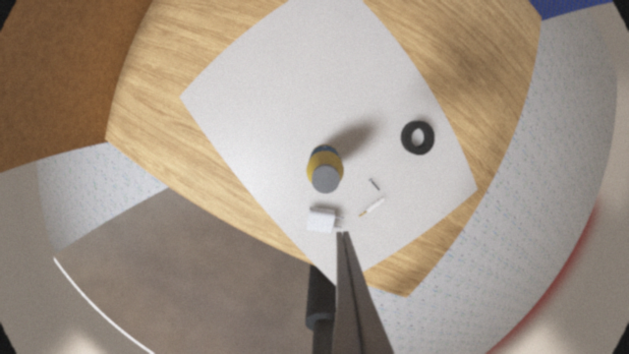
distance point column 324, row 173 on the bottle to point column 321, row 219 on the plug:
6 inches.
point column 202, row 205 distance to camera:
15.2 inches.
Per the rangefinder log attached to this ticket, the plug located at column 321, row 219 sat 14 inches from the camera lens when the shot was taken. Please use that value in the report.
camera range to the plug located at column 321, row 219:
14 inches.
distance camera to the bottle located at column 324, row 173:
8.8 inches.
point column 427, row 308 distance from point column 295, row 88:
89.3 inches.
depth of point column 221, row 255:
27.2 inches.
